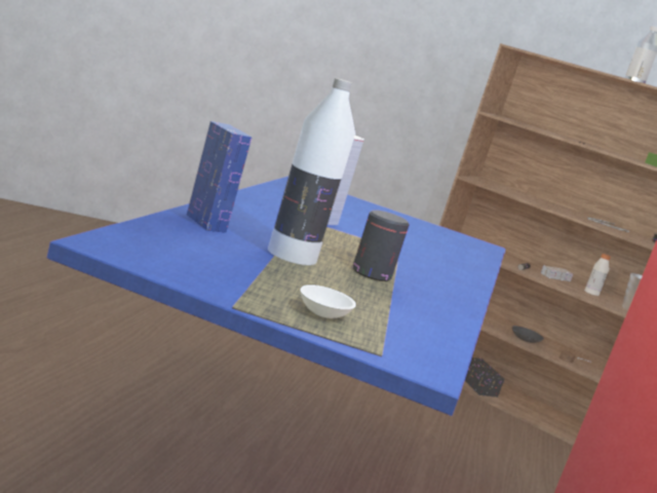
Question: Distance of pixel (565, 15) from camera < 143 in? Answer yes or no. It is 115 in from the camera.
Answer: Yes

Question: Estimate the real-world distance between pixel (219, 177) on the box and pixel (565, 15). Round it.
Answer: 88 in

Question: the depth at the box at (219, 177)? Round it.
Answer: 42 in

